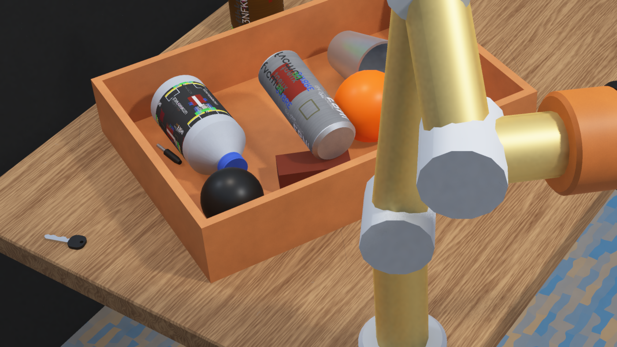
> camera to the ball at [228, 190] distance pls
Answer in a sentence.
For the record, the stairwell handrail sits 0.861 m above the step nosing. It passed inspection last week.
The depth is 1.27 m.
